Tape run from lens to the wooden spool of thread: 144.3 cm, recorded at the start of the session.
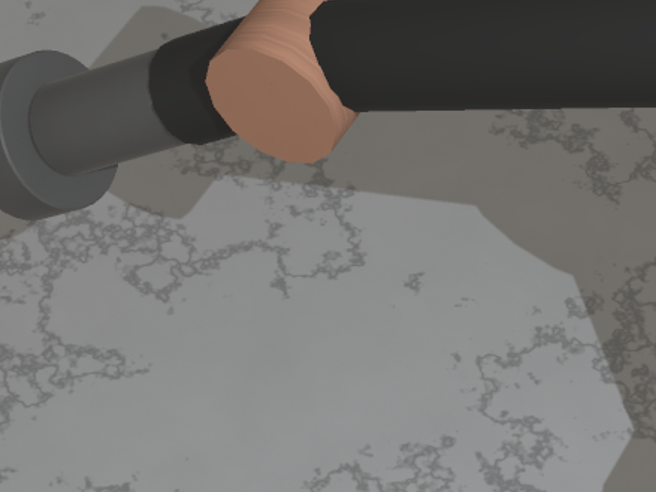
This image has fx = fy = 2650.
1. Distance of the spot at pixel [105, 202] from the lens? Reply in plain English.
That's 132.8 cm.
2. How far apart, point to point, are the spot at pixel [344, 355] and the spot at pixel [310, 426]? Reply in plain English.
My estimate is 4.5 cm.
